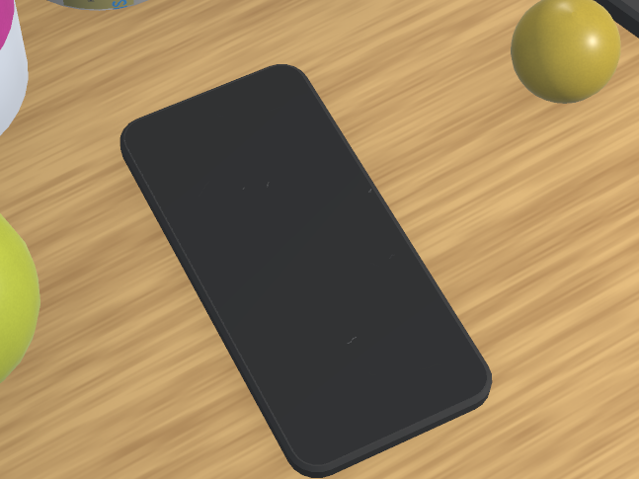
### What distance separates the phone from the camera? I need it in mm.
About 573 millimetres.

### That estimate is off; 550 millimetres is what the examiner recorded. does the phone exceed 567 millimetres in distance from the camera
No.

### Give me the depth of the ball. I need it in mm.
About 562 millimetres.

